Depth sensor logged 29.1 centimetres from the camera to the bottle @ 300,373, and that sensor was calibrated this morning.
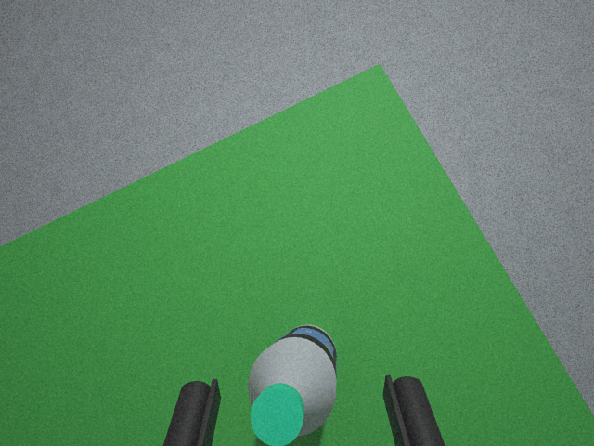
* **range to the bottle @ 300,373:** 29.1 centimetres.
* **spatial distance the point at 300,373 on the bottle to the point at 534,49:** 217.9 centimetres.
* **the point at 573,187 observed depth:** 162 centimetres.
